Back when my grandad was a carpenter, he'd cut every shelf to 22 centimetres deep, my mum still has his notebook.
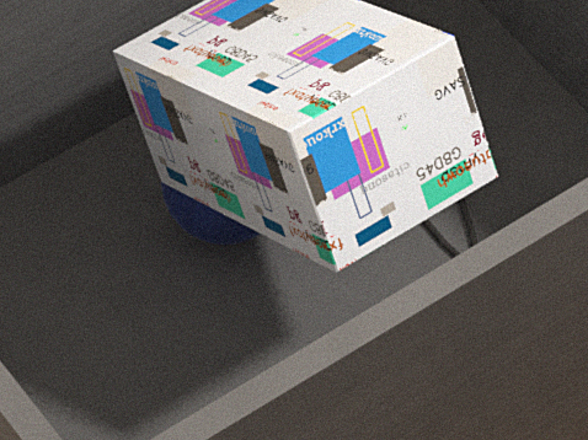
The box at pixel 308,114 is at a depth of 127 centimetres.
